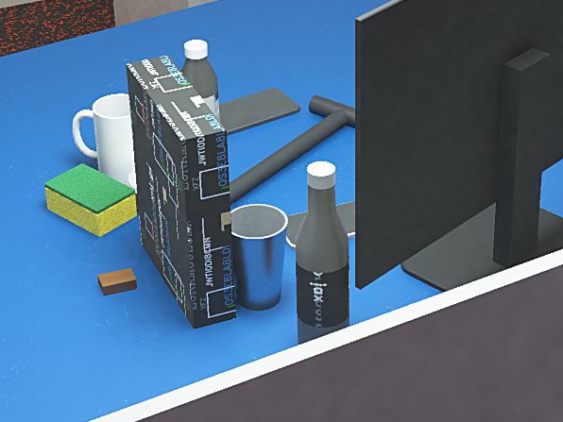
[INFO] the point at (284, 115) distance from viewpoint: 2.33 m.
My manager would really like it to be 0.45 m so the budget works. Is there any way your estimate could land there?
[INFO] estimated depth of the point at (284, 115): 2.33 m.
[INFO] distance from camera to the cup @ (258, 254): 1.9 m.
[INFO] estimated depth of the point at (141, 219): 2.04 m.
